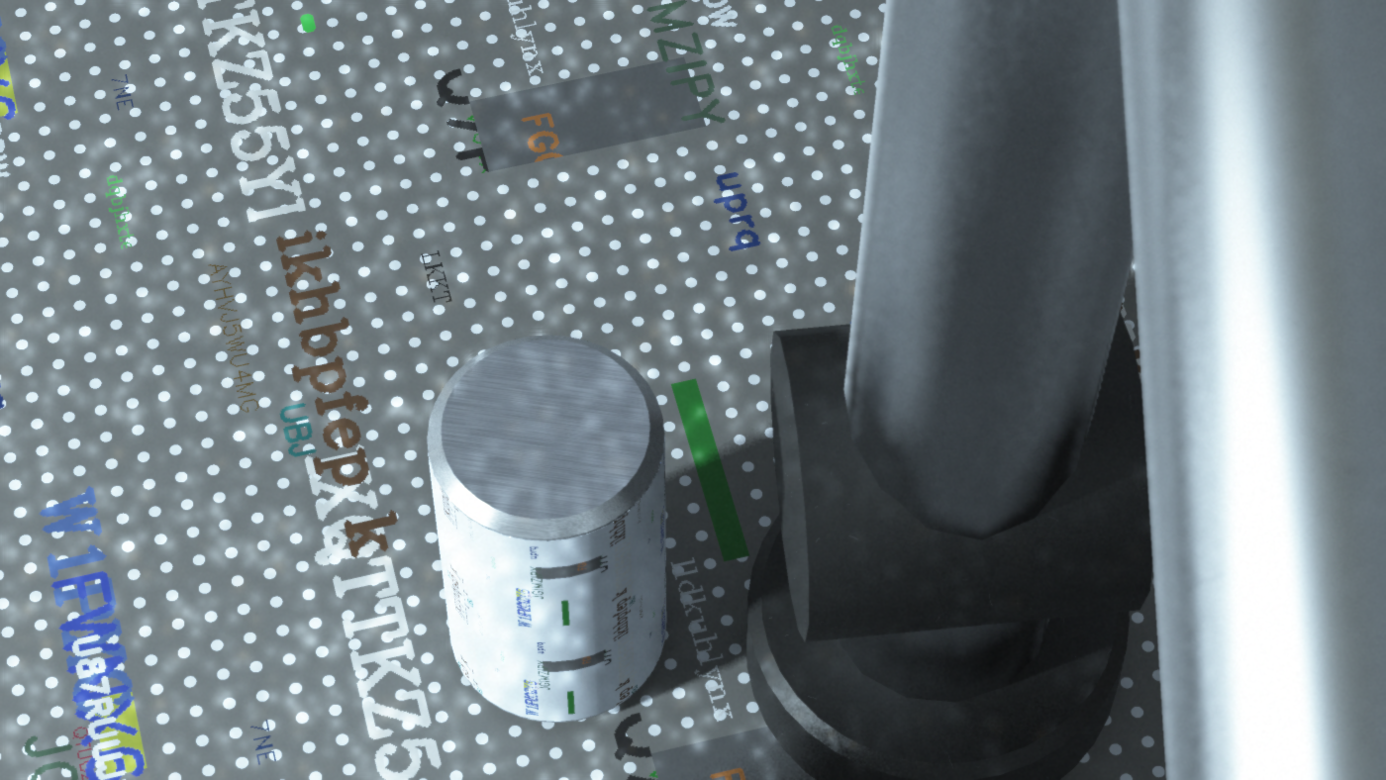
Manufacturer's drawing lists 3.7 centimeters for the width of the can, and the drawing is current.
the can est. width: 3.7 centimeters
